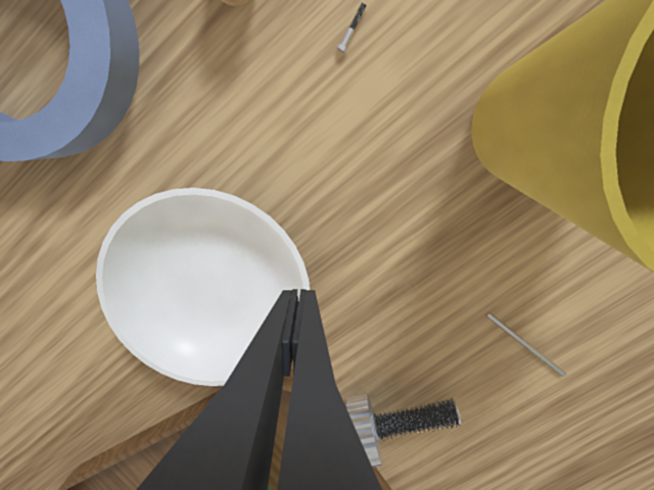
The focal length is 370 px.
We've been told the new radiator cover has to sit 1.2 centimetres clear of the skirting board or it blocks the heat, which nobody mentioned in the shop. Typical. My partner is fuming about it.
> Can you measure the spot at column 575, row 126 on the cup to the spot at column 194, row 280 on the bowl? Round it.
Approximately 18 centimetres.
